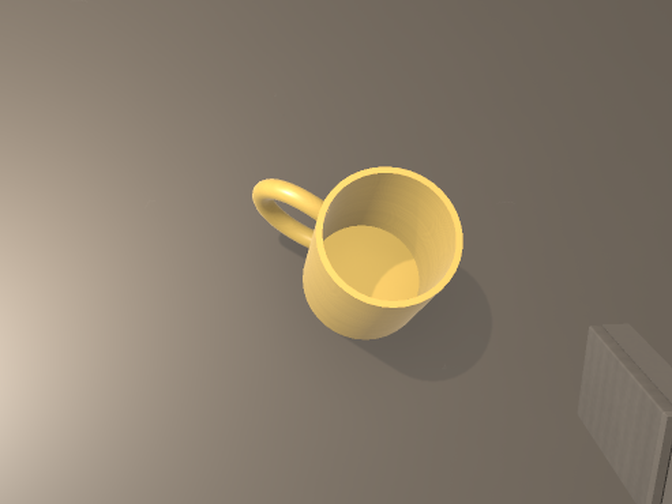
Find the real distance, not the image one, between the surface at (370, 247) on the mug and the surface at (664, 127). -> 196 millimeters.
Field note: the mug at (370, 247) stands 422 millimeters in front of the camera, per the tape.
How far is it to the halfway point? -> 211 millimeters.
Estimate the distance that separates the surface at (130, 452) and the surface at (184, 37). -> 245 millimeters.
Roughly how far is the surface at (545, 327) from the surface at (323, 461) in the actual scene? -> 143 millimeters.
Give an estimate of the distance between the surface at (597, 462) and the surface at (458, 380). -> 83 millimeters.
